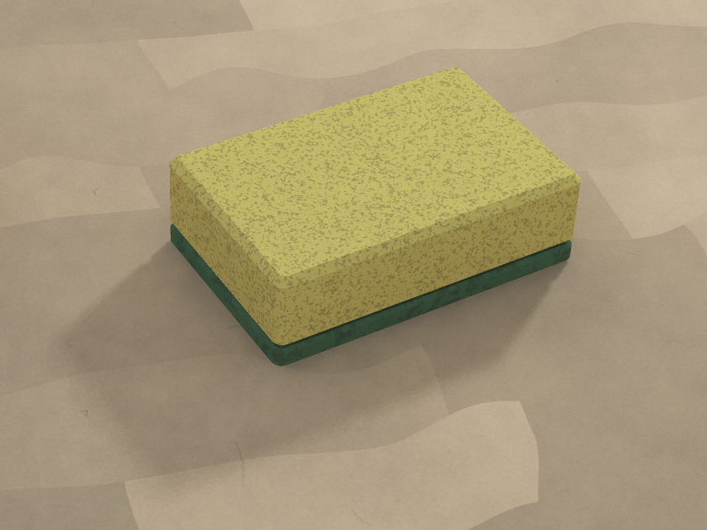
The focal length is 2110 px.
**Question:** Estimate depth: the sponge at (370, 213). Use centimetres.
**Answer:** 53

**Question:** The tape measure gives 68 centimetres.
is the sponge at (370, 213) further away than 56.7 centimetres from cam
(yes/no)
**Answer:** Yes

